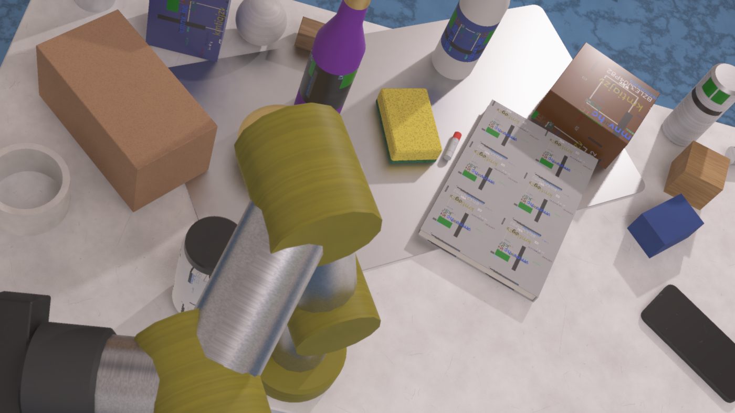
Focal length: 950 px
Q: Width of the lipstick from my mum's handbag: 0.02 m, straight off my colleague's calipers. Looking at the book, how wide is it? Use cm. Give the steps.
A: Depth ≈ 121.5 cm
Edges: (453, 168), (567, 231)
Size in the image = √((567 - 453)² + (231 - 168)²) = 130 px
Real size = depth × size in the image / focal length = 121.5 × 130 / 950 = 16.6 cm
